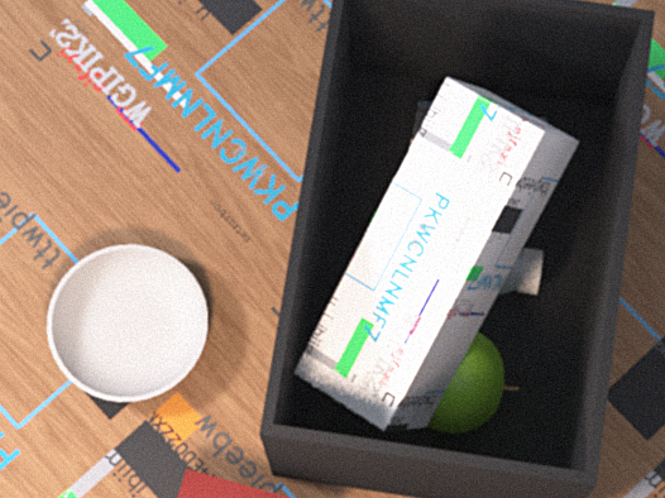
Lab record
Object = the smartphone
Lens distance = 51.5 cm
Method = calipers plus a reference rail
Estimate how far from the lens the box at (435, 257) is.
119.9 cm
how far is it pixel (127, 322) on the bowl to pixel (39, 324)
6.1 cm
